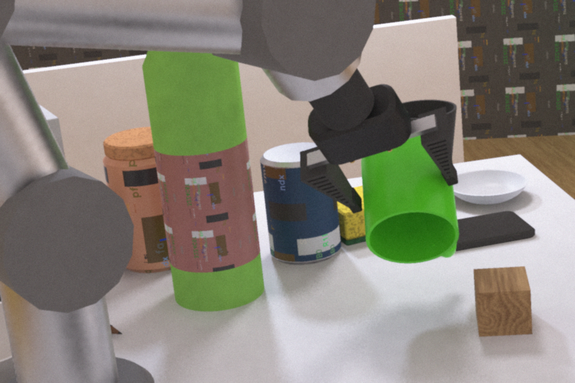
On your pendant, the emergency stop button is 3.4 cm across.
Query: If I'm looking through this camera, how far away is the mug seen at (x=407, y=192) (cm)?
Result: 103.9 cm.
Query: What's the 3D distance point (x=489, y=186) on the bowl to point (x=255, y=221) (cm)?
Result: 35.3 cm.
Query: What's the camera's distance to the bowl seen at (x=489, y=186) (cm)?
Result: 137.8 cm.
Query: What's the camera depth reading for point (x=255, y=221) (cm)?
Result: 114.4 cm.
